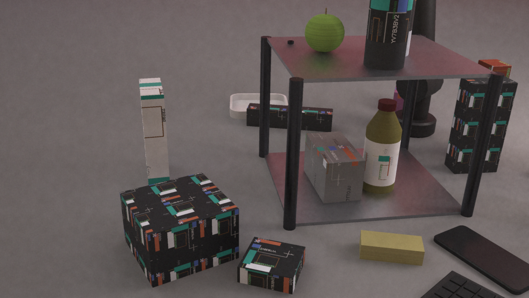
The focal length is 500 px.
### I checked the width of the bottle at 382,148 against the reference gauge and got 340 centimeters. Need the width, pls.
340 centimeters can't be right. It looks like about 5.8 centimeters.

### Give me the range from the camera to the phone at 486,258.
71 centimeters

